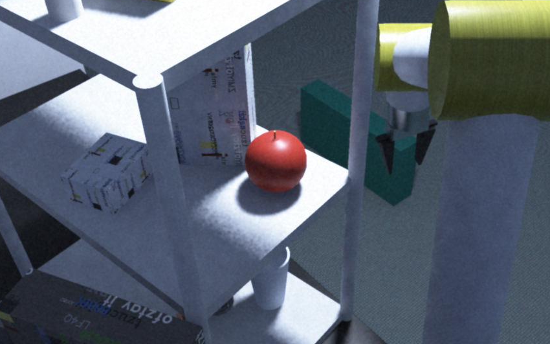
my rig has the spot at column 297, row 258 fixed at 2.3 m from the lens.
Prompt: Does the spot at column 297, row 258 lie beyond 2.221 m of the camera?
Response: Yes

